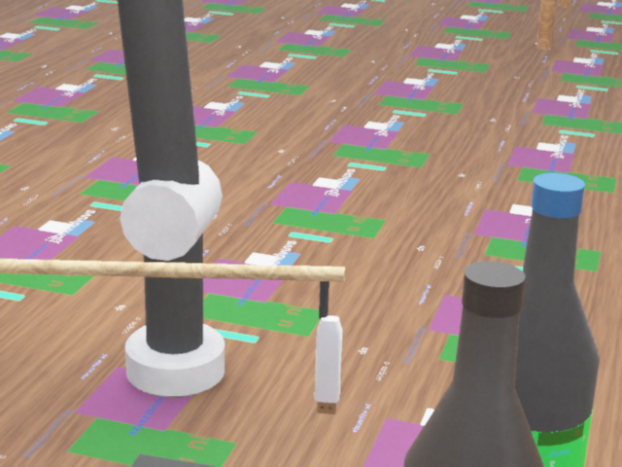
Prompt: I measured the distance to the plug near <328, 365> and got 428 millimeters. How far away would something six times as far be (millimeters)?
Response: 2568 millimeters

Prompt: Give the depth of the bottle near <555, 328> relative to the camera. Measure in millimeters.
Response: 622 millimeters

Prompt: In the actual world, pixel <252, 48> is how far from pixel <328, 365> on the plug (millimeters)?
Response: 1484 millimeters

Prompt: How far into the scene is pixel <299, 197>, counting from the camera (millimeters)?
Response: 1288 millimeters

